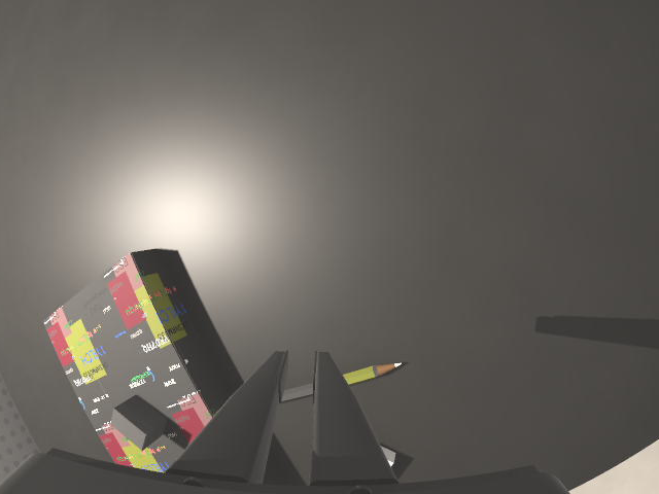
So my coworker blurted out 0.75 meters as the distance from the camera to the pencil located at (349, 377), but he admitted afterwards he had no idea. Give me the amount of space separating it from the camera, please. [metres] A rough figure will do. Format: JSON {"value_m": 0.27}
